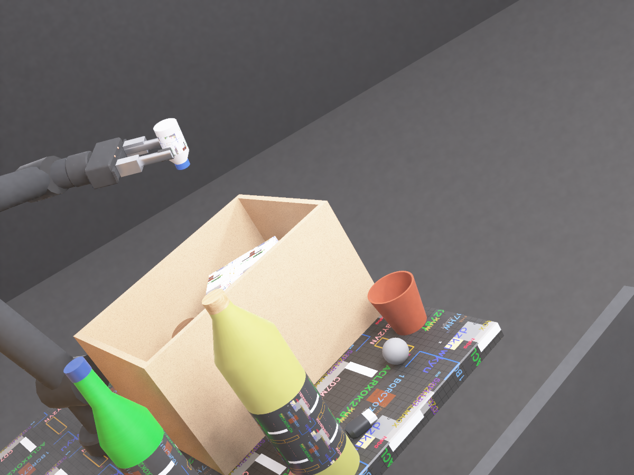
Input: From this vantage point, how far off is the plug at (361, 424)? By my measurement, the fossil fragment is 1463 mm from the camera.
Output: Along the camera's viewing axis, the plug at (361, 424) is 1189 mm out.
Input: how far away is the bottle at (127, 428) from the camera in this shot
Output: The camera is separated from the bottle at (127, 428) by 1108 mm.
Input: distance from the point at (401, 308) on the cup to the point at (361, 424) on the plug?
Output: The vector from the point at (401, 308) on the cup to the point at (361, 424) on the plug has a length of 199 mm.
